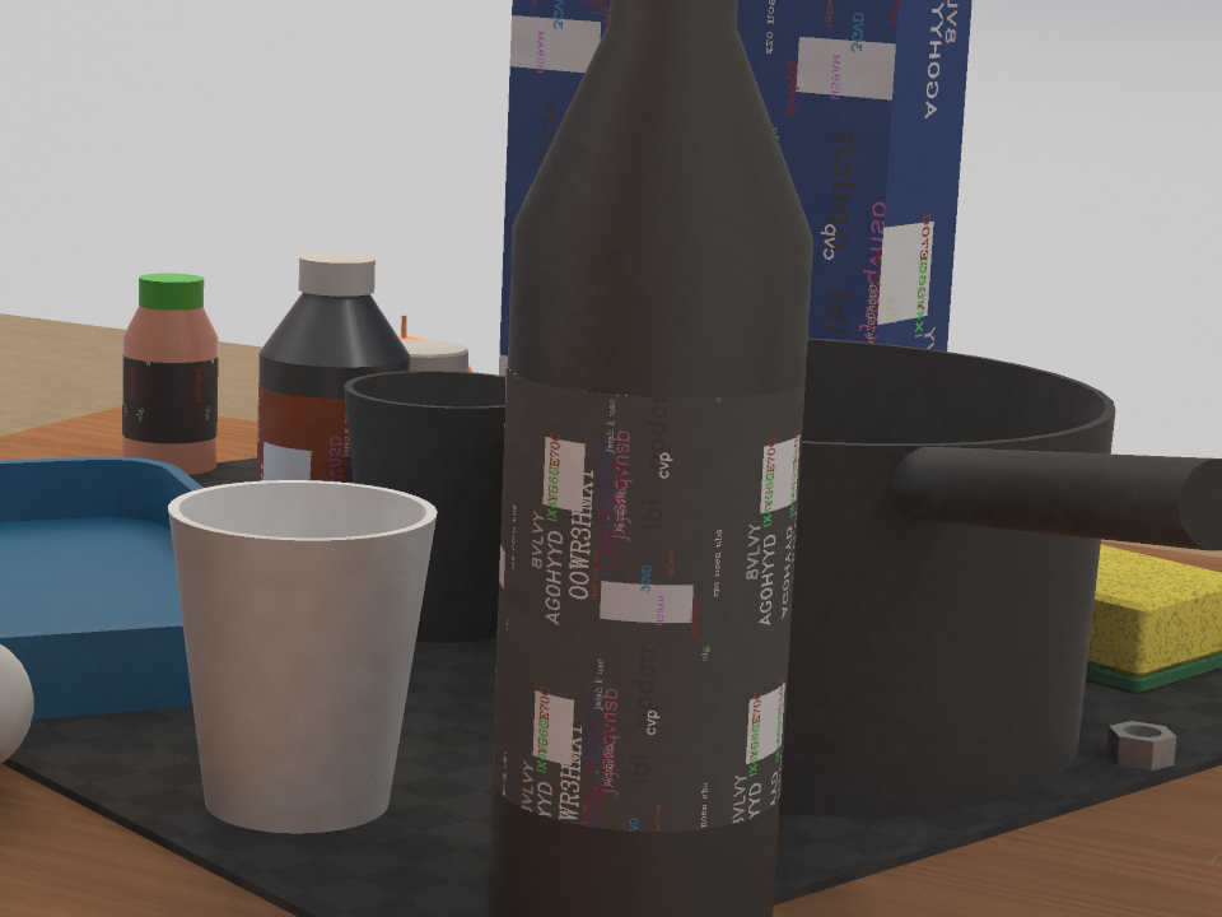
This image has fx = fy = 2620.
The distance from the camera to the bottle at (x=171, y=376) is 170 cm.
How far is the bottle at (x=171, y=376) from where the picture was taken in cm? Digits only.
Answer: 170
